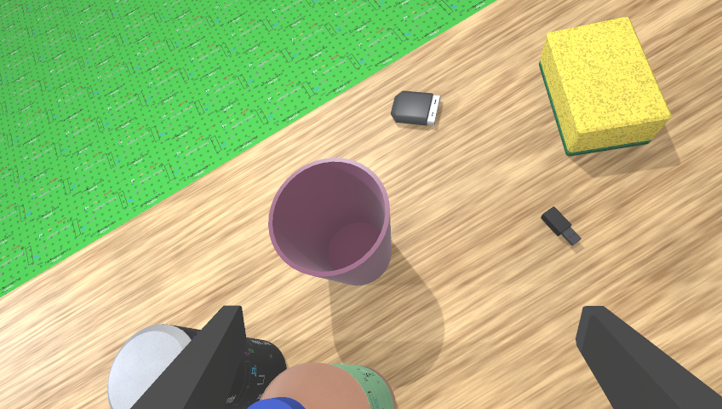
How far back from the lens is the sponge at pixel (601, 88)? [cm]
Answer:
32.4
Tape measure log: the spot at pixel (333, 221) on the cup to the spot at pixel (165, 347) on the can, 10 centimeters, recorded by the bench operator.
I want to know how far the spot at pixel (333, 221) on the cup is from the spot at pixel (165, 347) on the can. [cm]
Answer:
10
